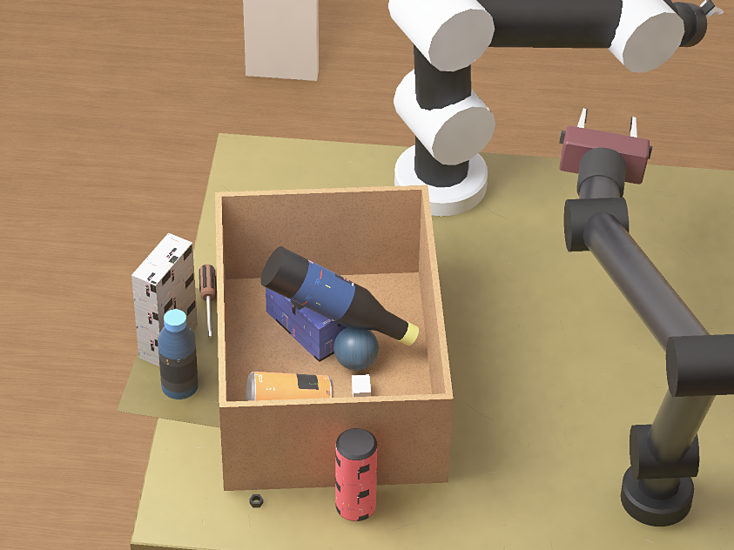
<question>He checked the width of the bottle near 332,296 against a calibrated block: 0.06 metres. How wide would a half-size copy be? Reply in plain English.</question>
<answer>It works out to 0.03 metres.</answer>
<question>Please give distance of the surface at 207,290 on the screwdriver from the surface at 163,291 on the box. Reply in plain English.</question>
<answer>The 3D distance between the surface at 207,290 on the screwdriver and the surface at 163,291 on the box comes to 0.18 metres.</answer>
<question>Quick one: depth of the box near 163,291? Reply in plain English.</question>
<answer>The distance between the lens and the box near 163,291 is 3.11 metres.</answer>
